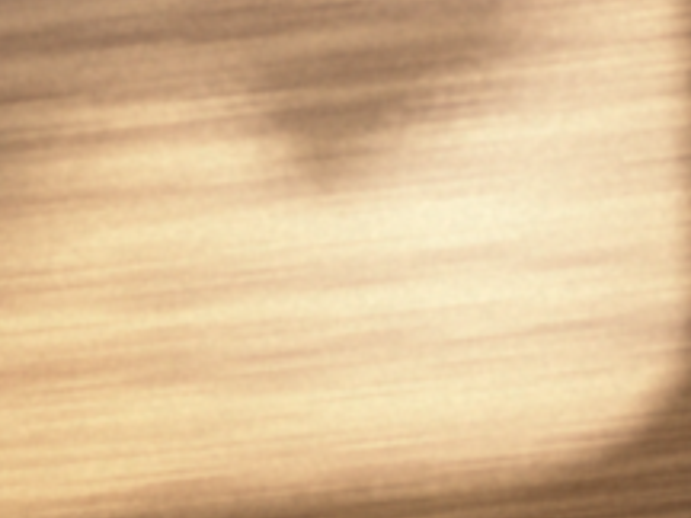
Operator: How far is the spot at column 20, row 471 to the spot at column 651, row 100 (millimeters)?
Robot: 77
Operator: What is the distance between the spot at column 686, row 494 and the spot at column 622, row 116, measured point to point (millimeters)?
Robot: 44
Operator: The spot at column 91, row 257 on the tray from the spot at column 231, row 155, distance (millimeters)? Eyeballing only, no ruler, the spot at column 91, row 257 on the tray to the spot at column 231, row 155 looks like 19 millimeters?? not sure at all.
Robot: 18
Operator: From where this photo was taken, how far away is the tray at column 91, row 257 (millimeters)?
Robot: 171
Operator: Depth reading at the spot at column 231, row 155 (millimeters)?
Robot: 169
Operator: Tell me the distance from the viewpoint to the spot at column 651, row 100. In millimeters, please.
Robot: 171
